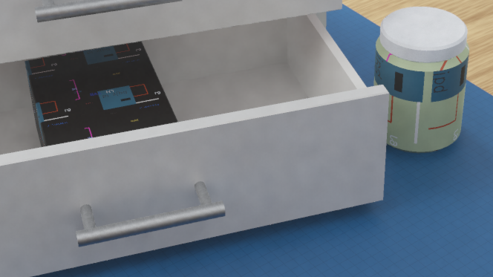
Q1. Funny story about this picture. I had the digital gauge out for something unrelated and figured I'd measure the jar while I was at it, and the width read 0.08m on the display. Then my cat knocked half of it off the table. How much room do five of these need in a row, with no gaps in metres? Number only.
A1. 0.4

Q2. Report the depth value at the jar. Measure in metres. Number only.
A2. 0.86

